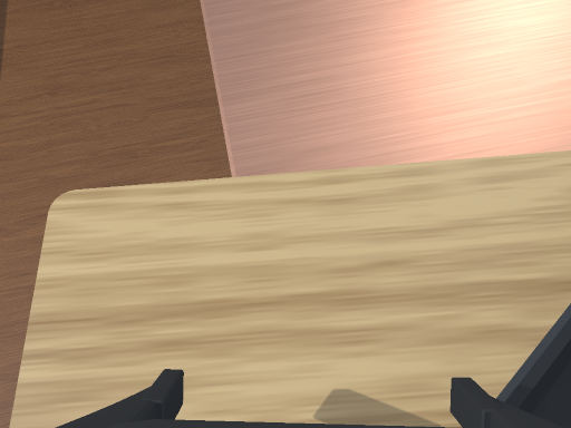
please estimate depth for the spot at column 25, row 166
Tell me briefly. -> Estimated at 1.296 meters.
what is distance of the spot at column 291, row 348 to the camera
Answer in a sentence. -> The camera is 0.188 meters from the spot at column 291, row 348.
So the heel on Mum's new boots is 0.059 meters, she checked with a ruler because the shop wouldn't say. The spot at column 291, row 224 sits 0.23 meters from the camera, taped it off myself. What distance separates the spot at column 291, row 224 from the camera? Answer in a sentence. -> You said it's 0.23 meters.
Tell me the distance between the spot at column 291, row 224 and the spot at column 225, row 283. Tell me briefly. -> 0.04 meters
